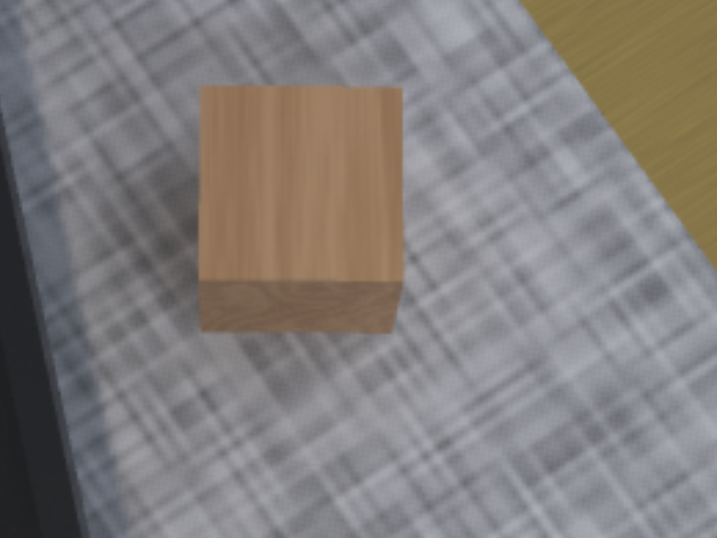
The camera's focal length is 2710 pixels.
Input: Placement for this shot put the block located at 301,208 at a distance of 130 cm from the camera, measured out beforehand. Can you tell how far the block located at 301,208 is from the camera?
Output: 130 cm.
